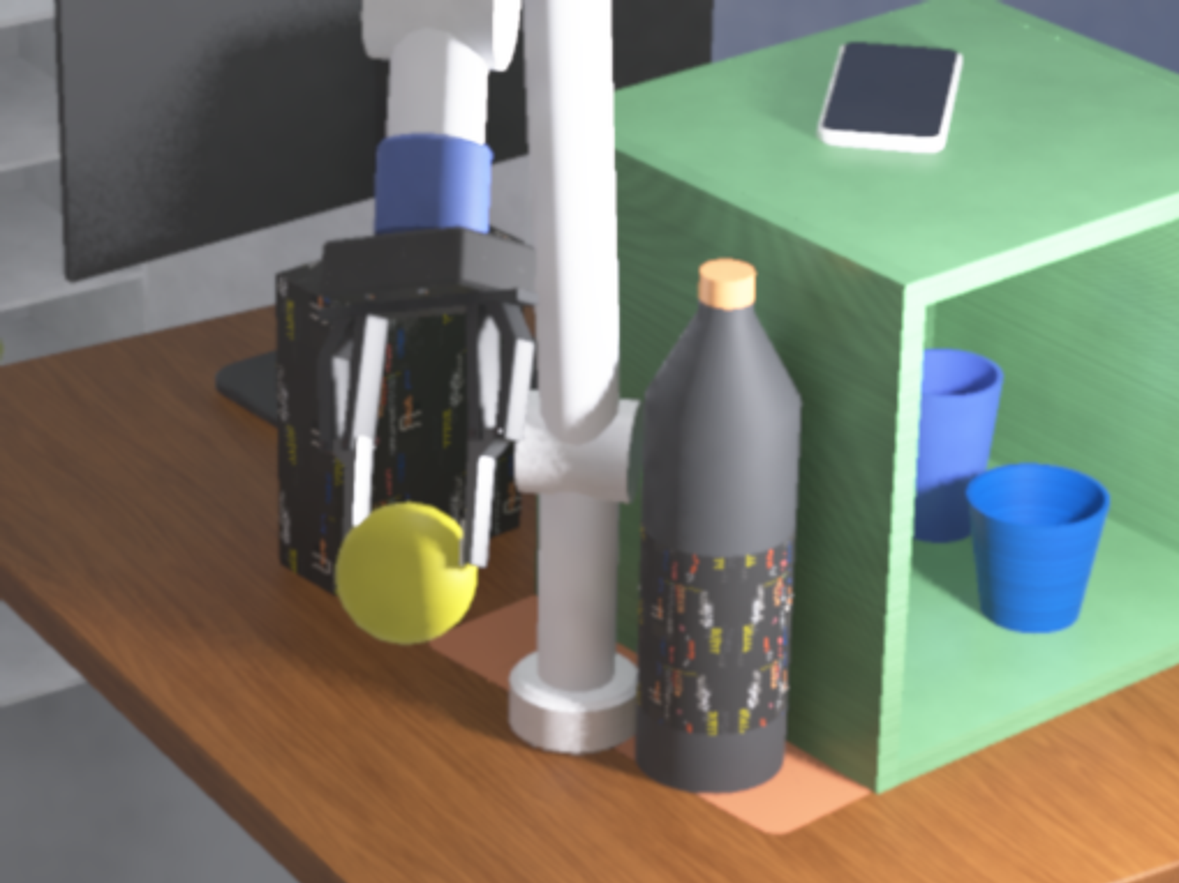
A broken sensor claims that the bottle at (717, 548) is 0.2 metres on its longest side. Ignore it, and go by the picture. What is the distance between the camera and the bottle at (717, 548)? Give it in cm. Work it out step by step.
Real span: about 31.7 cm
Endpoints: (710, 794), (726, 262)
Apparent span = sqrt((726 - 710)^2 + (794 - 262)^2) = 532 px
Focal length: about 4440 px
Depth = focal length * real span / apparent span = 4440 * 31.7 / 532 = 264.6 cm
